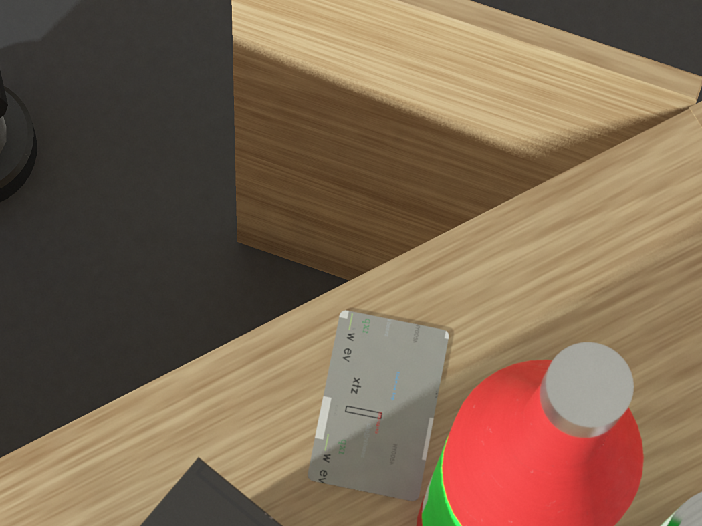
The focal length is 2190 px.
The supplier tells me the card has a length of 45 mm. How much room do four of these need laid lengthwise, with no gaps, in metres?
0.18 meters
